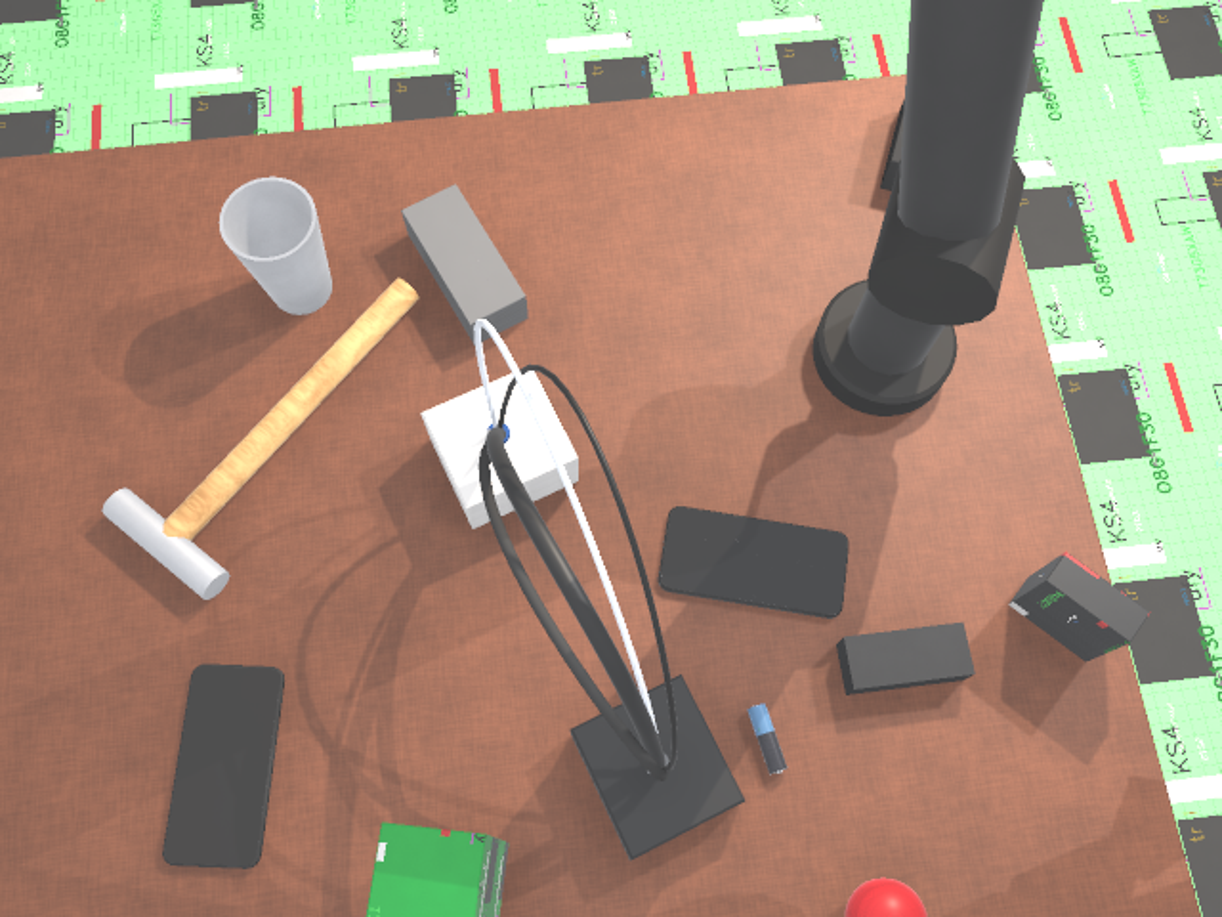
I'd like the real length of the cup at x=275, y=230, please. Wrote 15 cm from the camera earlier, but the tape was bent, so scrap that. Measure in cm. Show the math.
Distance ≈ 94.3 cm
Edges: (241, 187), (329, 293)
Apparent size = √((329 - 241)² + (293 - 187)²) = 138 px
Focal length ≈ 1170 px
Real size = distance · apparent size / focal length = 94.3 · 138 / 1170 = 11.1 cm
